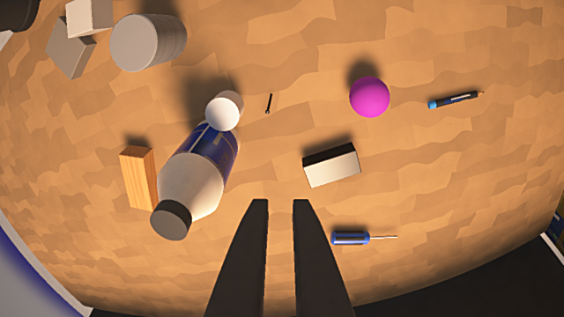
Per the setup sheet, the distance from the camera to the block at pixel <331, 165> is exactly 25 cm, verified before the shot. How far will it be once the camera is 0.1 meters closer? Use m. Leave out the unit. 0.15
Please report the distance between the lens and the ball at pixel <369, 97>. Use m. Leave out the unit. 0.2
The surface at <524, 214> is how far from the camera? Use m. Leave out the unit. 0.316
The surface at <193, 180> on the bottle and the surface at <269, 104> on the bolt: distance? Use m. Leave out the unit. 0.111
